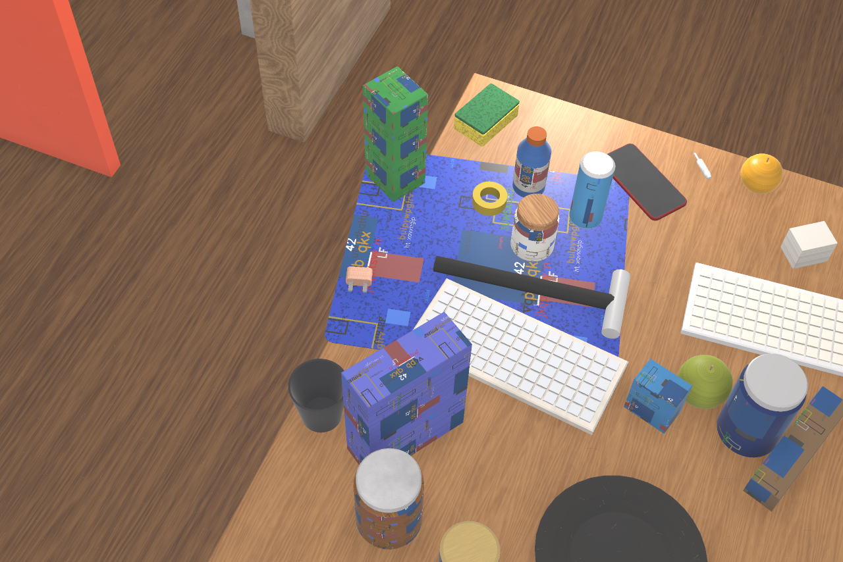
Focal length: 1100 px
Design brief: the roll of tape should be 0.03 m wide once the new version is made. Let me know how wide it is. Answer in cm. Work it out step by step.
Depth ≈ 175.7 cm
Edge pixels: (472, 198), (506, 198)
Span in pixels = 506 - 472 = 34 px
Actual span = depth * span in pixels / focal length = 175.7 * 34 / 1100 = 5.4 cm
